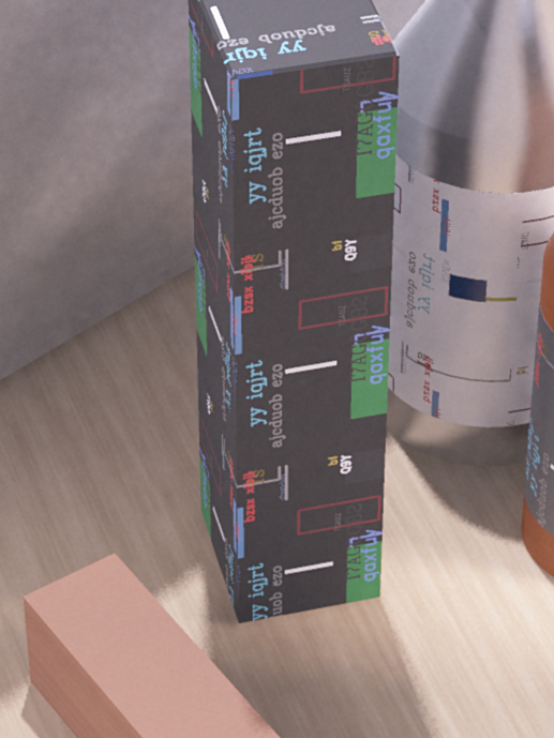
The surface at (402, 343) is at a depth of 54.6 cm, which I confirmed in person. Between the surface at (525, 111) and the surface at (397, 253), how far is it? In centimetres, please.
4.6 cm
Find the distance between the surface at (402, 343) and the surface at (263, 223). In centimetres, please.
9.2 cm
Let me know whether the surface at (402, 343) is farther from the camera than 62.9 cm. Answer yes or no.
no
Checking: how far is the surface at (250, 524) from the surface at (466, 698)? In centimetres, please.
5.2 cm
